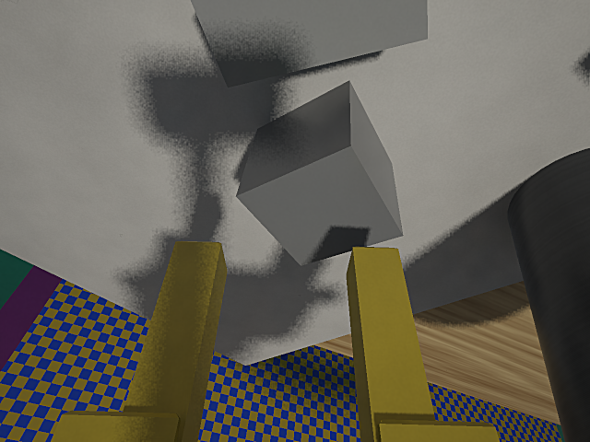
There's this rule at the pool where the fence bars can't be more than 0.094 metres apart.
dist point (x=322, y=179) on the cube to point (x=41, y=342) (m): 0.554
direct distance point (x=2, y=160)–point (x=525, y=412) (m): 0.474
